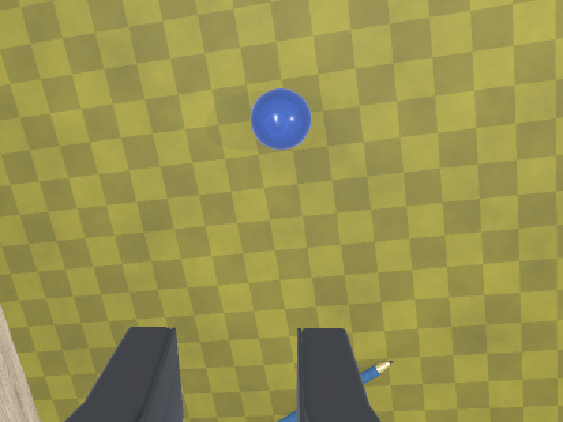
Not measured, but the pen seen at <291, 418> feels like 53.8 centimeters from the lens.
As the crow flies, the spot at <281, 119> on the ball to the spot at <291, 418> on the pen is 27.2 centimeters.
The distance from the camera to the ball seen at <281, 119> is 36 centimeters.
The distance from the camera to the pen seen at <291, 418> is 48.1 centimeters.
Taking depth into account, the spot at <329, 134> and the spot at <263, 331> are 17.9 centimeters apart.
